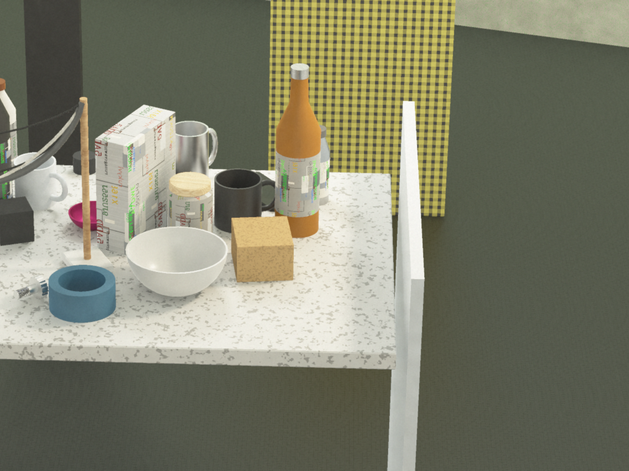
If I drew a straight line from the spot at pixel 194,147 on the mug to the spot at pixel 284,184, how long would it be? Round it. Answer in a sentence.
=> A straight line from the spot at pixel 194,147 on the mug to the spot at pixel 284,184 would be 0.2 meters long.
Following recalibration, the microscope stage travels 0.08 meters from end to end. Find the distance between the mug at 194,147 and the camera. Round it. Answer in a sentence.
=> The camera sees the mug at 194,147 at a depth of 4.2 meters.
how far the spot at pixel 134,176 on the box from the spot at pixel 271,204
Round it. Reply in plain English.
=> Straight-line distance, the spot at pixel 134,176 on the box to the spot at pixel 271,204: 0.3 meters.
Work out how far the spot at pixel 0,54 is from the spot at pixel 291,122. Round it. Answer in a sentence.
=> Between the spot at pixel 0,54 and the spot at pixel 291,122, the distance is 2.9 meters.
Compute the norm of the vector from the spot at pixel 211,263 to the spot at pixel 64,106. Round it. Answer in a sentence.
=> The spot at pixel 211,263 and the spot at pixel 64,106 are 1.6 meters apart.
